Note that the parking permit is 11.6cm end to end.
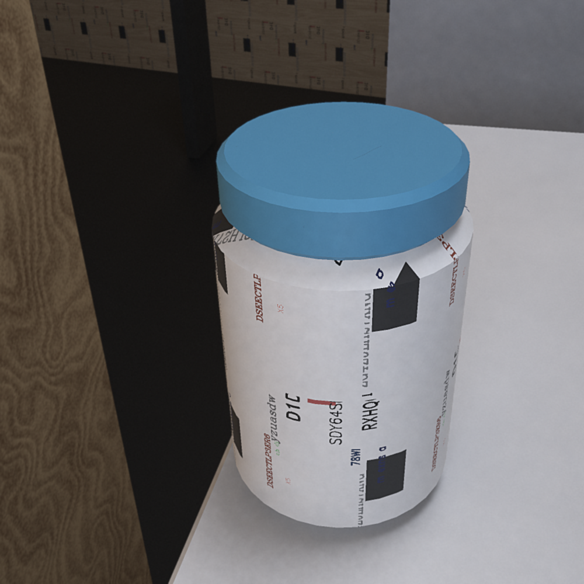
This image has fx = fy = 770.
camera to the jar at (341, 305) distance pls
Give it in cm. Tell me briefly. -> 17.2cm from the camera.
